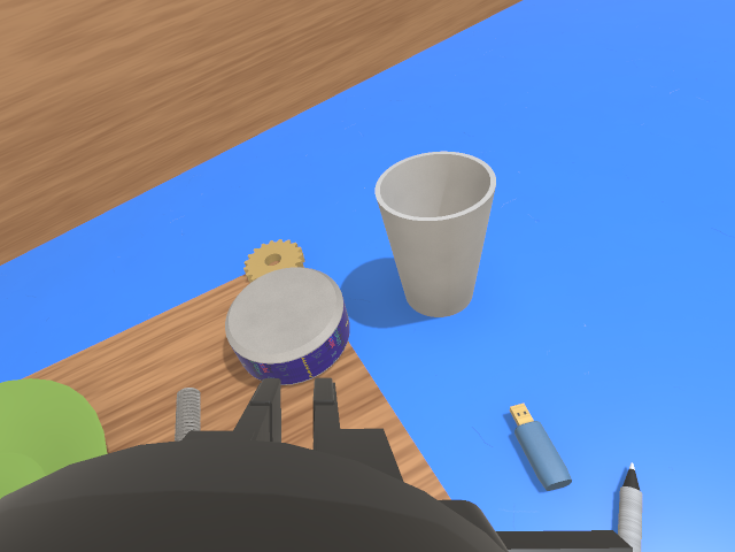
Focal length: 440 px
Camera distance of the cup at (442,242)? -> The cup at (442,242) sits about 258 mm away.
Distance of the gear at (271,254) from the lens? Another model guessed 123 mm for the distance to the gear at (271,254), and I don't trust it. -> It's roughly 381 mm from the lens.
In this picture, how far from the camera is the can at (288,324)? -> I'd say 288 mm.
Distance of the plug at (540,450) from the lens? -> Roughly 238 mm from the viewpoint.
